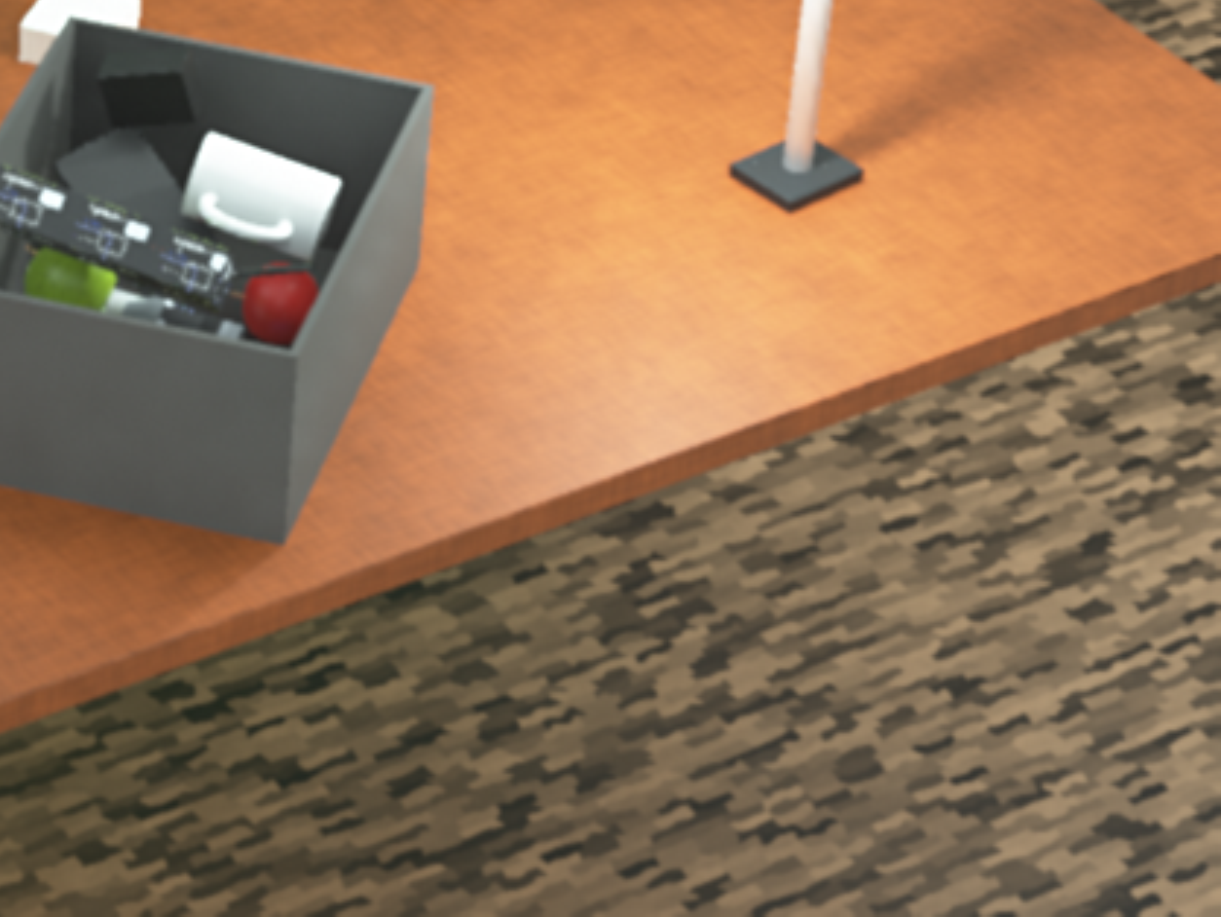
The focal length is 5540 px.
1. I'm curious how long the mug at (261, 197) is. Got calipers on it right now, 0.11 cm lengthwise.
0.11 cm can't be right. It looks like about 0.11 m.
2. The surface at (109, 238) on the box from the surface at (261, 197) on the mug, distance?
0.2 m
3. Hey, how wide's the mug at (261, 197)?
0.06 m
